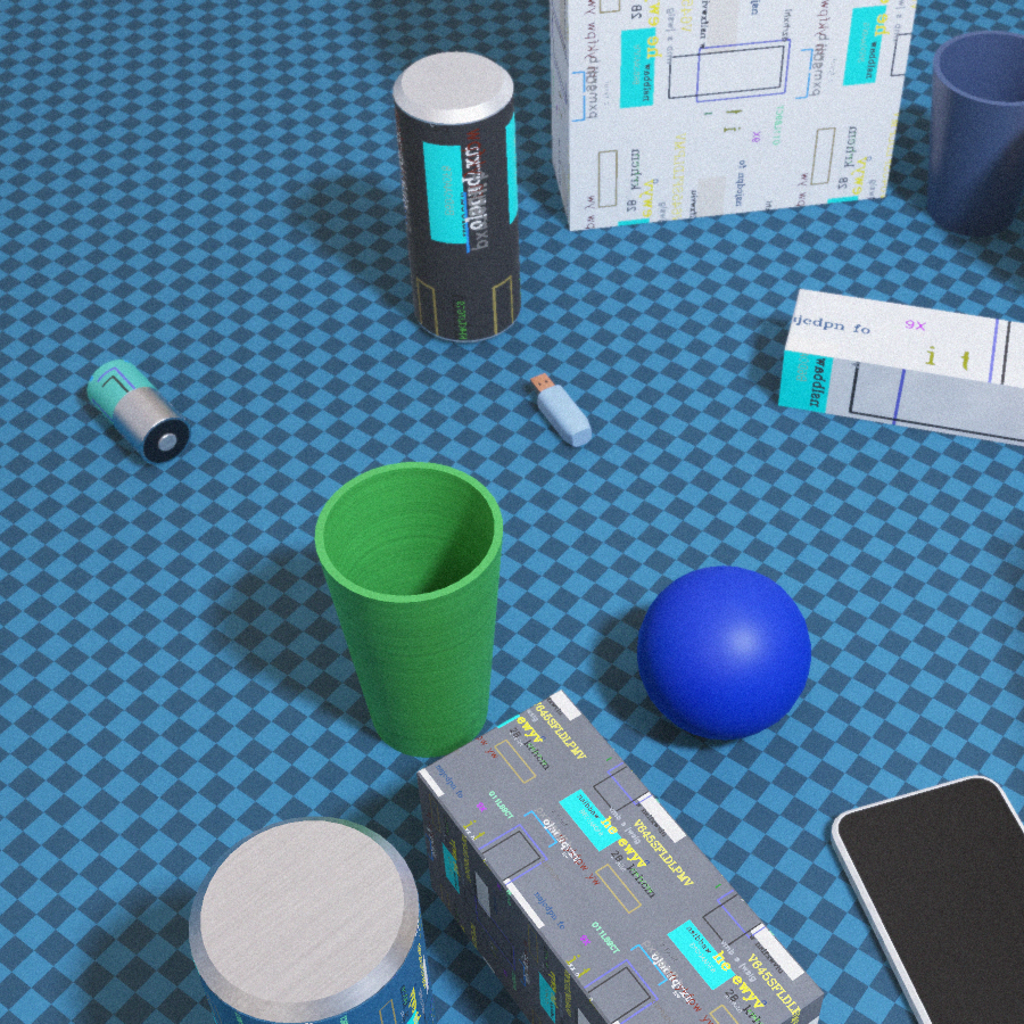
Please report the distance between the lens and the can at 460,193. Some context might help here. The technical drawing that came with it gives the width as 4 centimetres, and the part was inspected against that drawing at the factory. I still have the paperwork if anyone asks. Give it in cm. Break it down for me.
Real size = 4.0 cm (as stated)
Edge pixels: (404, 201), (517, 193)
Size in pixels = sqrt((517 - 404)^2 + (201 - 193)^2) = 113 px
Focal length ≈ 1690 px
Depth = focal length * real size / size in pixels = 1690 * 4.0 / 113 = 59.8 cm
